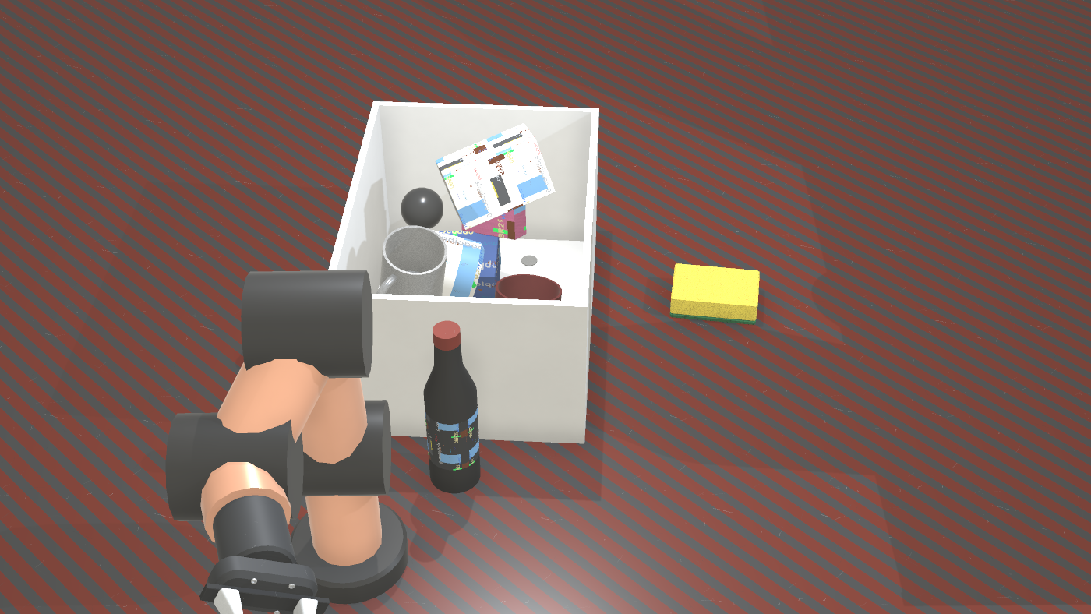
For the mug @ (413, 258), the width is 8 centimetres.
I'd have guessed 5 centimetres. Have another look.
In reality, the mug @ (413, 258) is 8 centimetres wide.
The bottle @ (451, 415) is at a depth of 166 centimetres.
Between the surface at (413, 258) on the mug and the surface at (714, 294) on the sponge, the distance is 41 centimetres.
